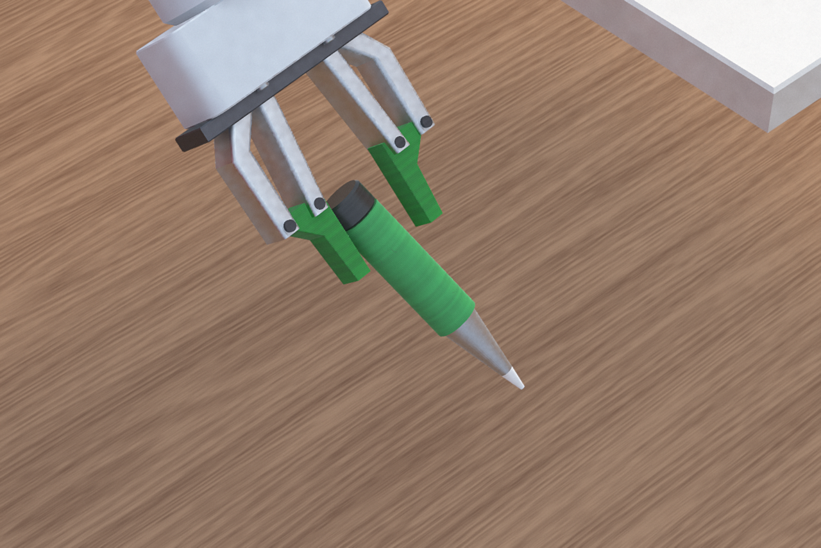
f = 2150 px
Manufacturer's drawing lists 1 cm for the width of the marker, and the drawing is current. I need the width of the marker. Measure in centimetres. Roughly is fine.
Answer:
1 cm
